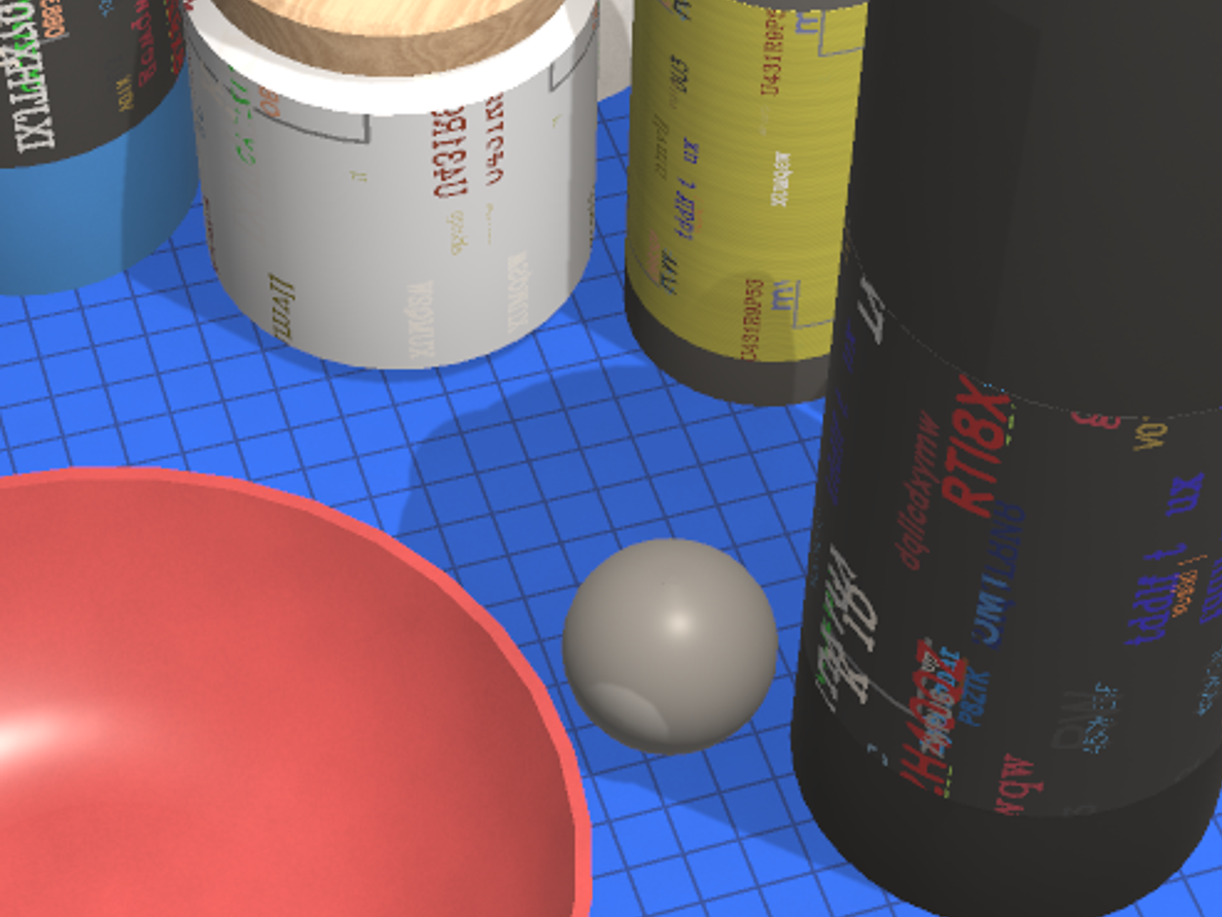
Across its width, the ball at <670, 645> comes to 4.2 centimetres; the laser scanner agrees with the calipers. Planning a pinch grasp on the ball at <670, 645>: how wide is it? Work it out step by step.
Actual size ≈ 4.2 cm (as stated)
Answer: 4.2 cm
